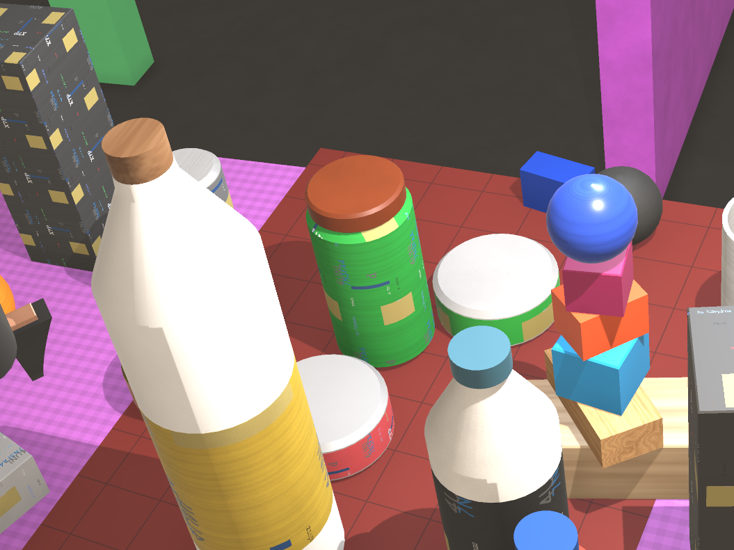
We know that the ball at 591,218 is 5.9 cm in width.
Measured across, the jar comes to 8.8 cm.
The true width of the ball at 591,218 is 5.9 cm.
